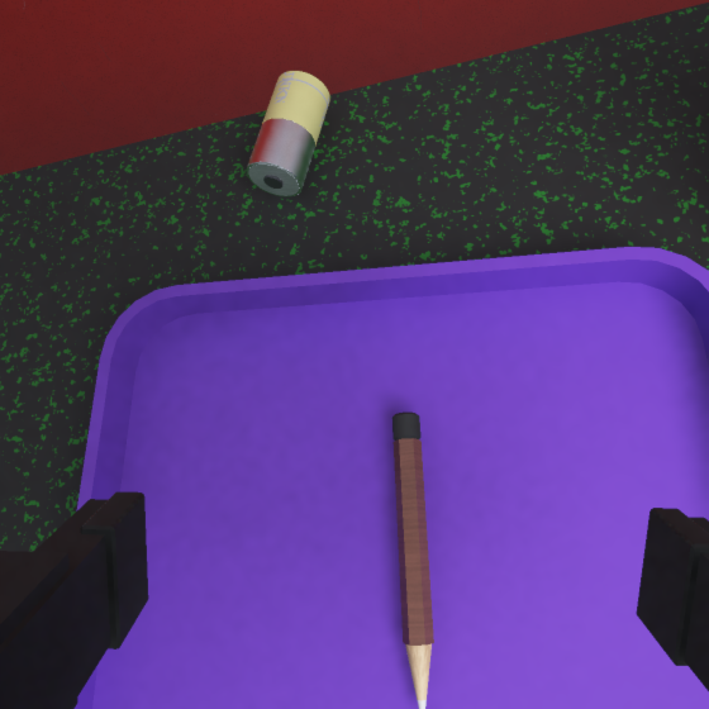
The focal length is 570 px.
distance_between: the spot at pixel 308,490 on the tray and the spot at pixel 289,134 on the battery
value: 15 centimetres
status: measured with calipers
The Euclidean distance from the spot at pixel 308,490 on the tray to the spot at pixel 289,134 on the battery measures 15 centimetres.
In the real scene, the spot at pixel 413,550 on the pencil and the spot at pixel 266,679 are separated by 6.9 centimetres, point to point.
